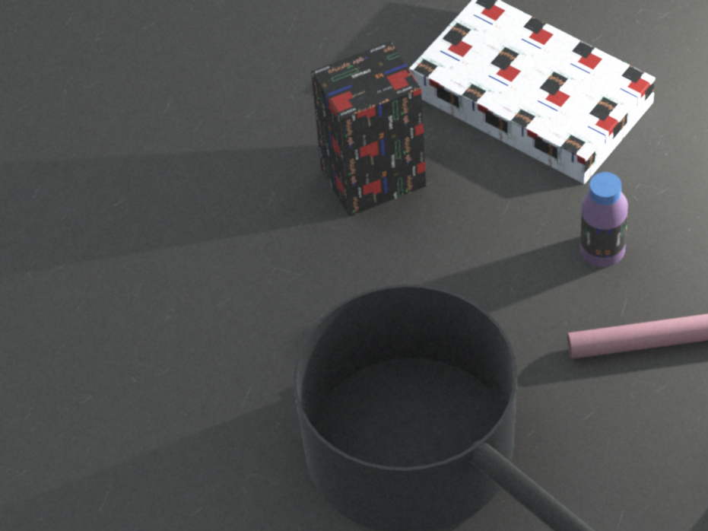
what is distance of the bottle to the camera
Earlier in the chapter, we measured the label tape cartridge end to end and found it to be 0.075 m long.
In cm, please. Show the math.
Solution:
Physical size ≈ 4.3 cm
Edge pixels: (581, 218), (626, 220)
Size in the image = sqrt((626 - 581)^2 + (220 - 218)^2) = 45 px
Focal length ≈ 2470 px
Distance = focal length * physical size / size in the image = 2470 * 4.3 / 45 = 236.0 cm
